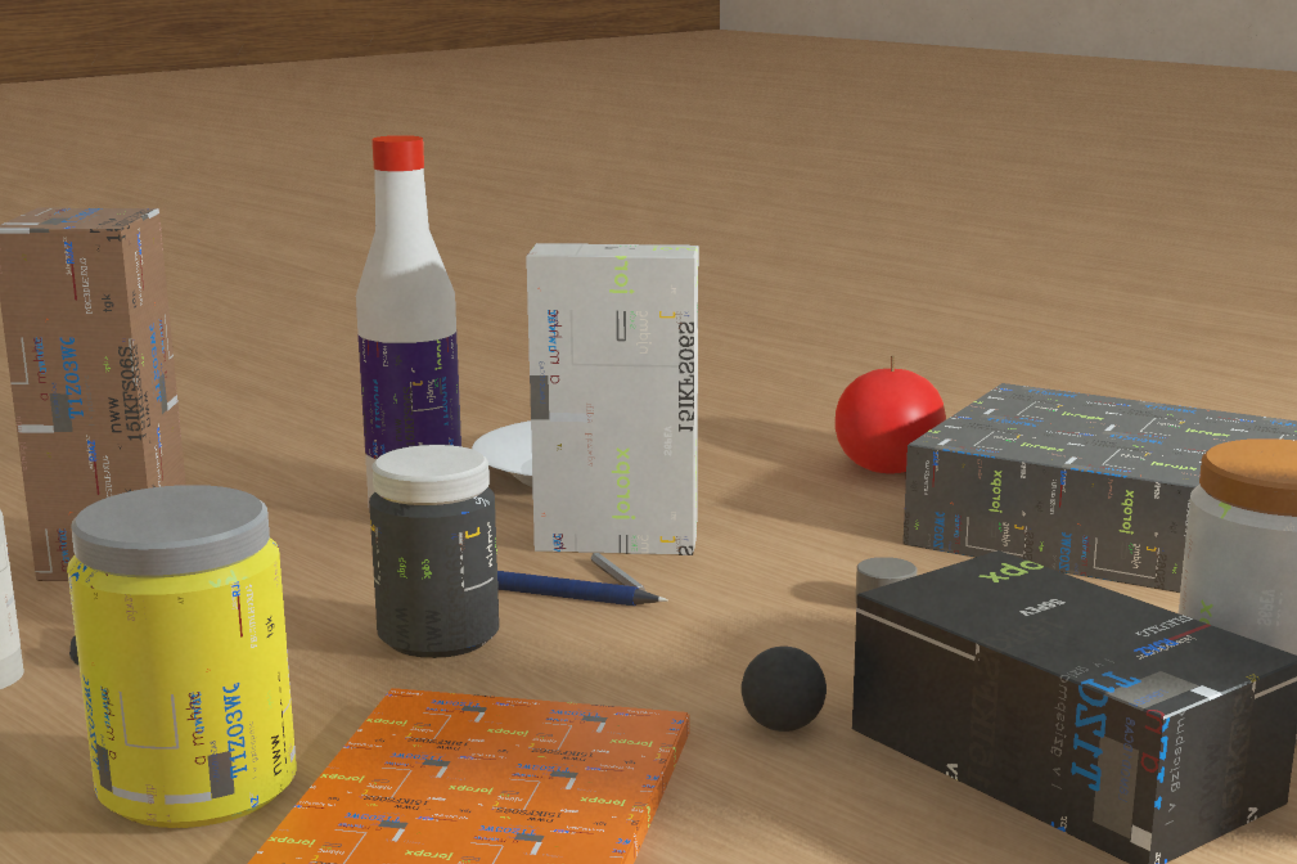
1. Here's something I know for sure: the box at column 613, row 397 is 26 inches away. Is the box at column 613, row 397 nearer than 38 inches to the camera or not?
yep
